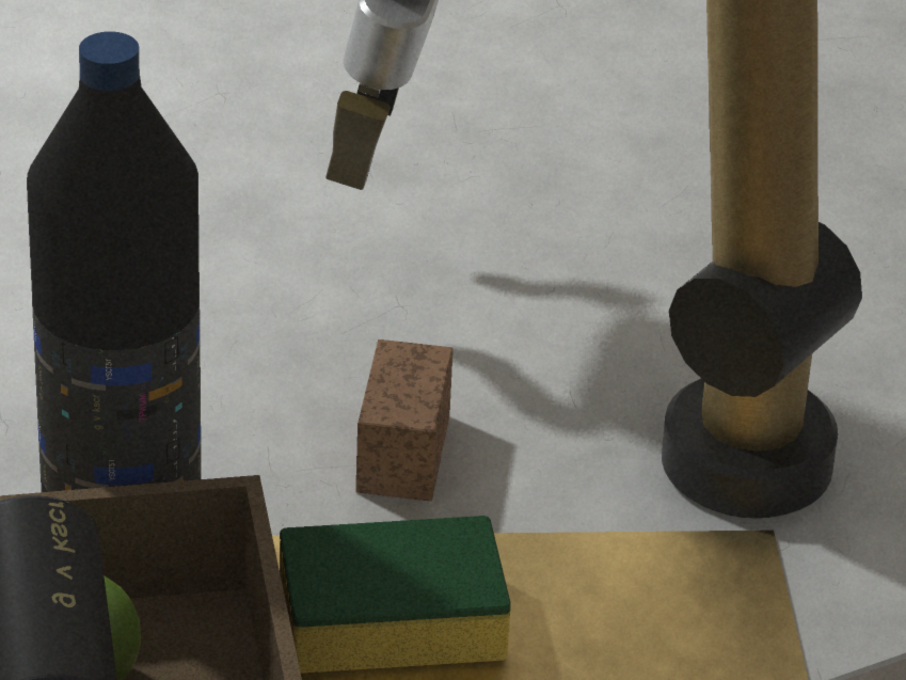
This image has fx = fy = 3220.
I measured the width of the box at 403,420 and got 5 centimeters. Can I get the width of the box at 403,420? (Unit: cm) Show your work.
Real size = 5.0 cm (as stated)
Answer: 5.0 cm
